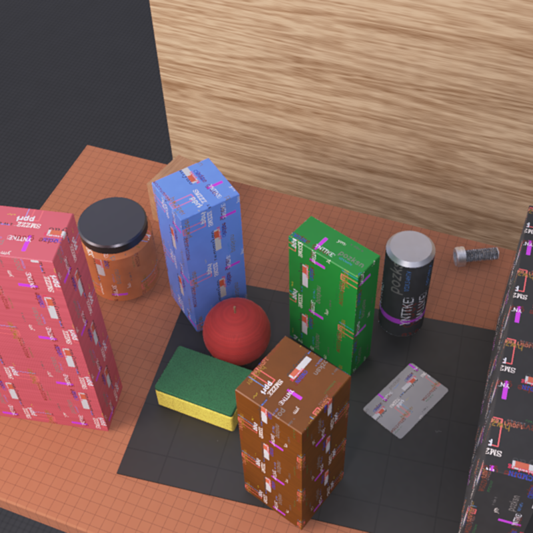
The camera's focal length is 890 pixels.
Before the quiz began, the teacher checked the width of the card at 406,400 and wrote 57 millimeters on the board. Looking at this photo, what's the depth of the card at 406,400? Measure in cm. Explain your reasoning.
True size = 5.7 cm (from the question)
Opposite edges: (389, 383), (422, 416)
Size in the image = √((422 − 389)² + (416 − 383)²) = 47 px
Distance from the camera = focal length × true size / size in the image = 890 × 5.7 / 47 = 107.9 cm
